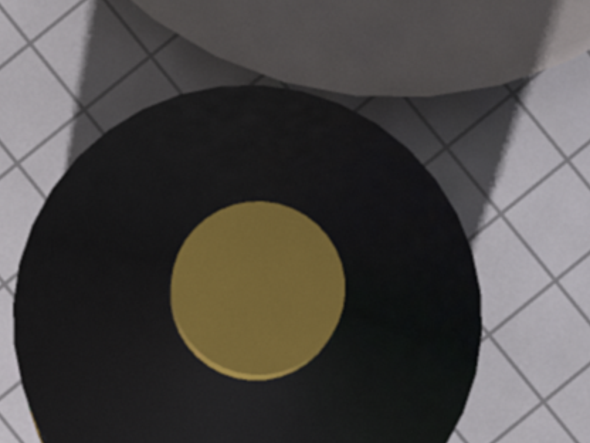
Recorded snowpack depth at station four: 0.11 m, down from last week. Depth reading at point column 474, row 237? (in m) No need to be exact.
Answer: 1.26 m
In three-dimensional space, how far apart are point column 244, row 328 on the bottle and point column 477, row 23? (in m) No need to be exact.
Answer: 0.31 m
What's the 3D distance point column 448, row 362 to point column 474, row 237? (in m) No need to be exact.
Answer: 0.25 m
